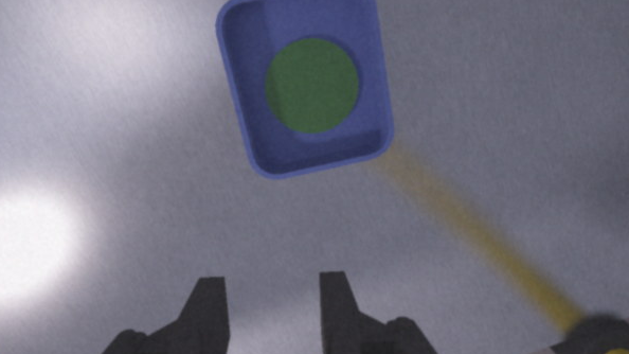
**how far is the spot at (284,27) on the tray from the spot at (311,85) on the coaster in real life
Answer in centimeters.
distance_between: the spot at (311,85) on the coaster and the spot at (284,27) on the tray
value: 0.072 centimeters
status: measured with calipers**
It looks closer to 5.6 centimeters, so I'd double-check that 0.072 centimeters.

